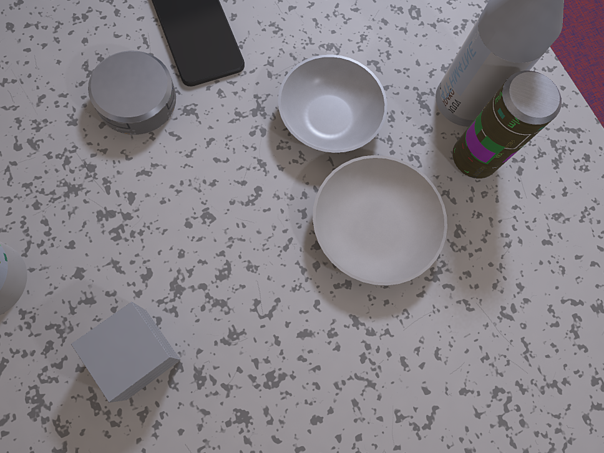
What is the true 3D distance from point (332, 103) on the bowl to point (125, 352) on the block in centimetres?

33.7 cm

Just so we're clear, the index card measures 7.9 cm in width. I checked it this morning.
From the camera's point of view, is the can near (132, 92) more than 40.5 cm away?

yes

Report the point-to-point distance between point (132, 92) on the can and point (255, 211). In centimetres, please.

17.4 cm

